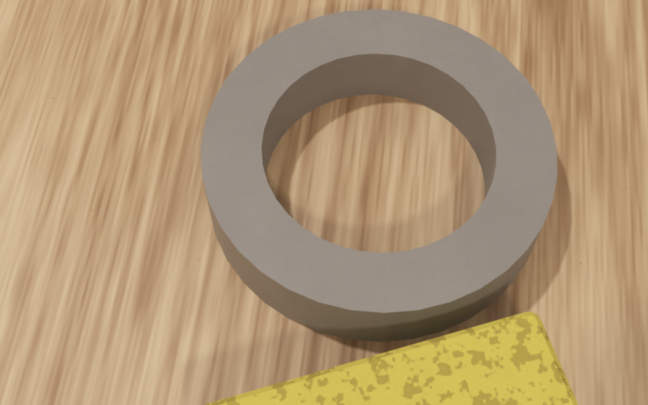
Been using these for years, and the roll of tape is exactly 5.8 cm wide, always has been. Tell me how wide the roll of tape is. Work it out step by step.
Physical span = 5.8 cm (your figure)
Answer: 5.8 cm
